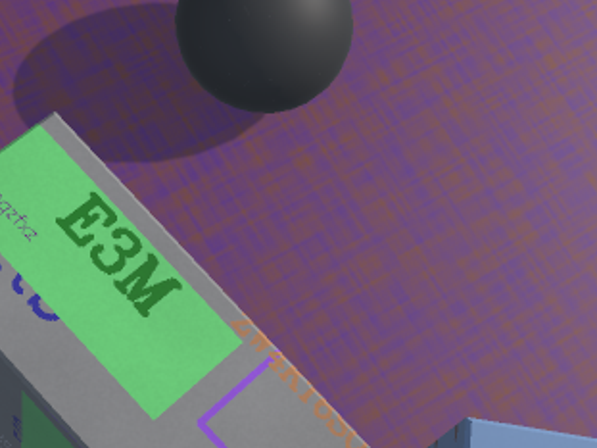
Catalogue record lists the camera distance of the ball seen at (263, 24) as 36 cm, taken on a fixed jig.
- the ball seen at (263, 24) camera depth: 36 cm
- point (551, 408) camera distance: 38.6 cm
